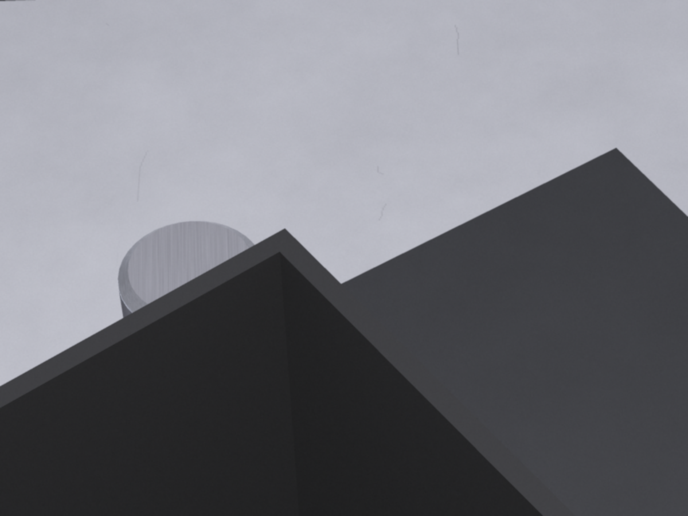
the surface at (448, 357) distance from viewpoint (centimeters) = 88.6
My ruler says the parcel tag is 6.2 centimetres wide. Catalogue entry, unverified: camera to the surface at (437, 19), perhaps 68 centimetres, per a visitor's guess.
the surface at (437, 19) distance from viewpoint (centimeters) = 108.2
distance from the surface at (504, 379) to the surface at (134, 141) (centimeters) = 24.6
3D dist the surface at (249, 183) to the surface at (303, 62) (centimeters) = 8.4
